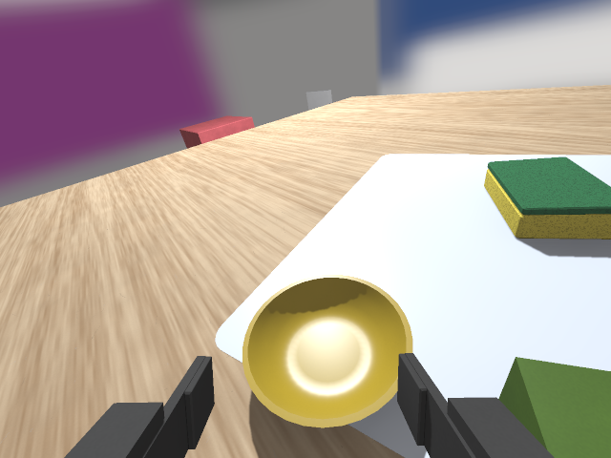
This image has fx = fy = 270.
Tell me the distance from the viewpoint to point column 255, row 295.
20.5 centimeters
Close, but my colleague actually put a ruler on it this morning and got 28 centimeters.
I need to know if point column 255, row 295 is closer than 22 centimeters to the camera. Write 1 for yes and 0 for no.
0
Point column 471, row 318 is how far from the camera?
21.4 centimeters
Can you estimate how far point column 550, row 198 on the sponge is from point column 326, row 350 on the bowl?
26.9 centimeters
